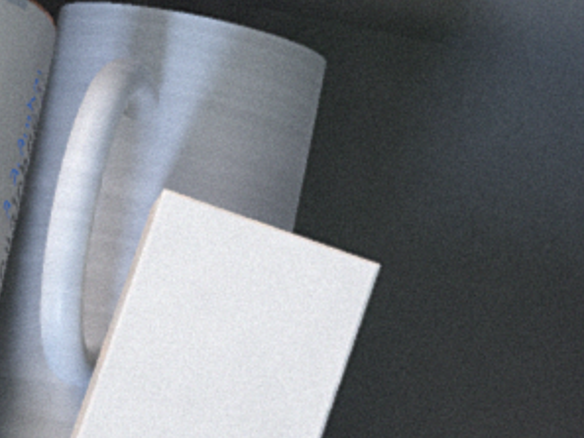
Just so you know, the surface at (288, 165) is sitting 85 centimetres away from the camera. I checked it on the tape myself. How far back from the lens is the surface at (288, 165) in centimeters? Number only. 85
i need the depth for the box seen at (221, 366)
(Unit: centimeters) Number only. 77.5
